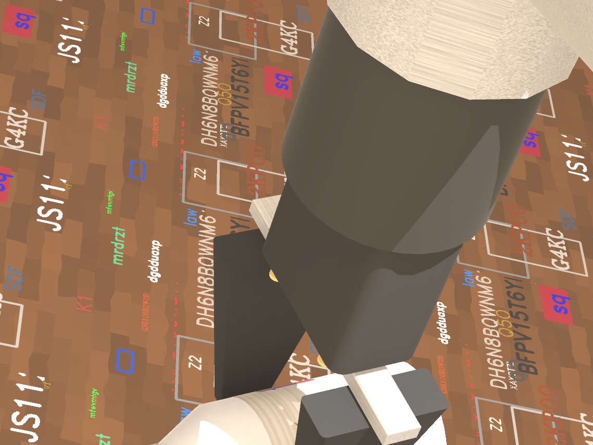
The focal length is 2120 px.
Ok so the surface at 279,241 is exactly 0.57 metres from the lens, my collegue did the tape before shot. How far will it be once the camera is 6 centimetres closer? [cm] 51 centimetres
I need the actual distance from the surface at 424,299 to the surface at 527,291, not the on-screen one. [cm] 193 centimetres
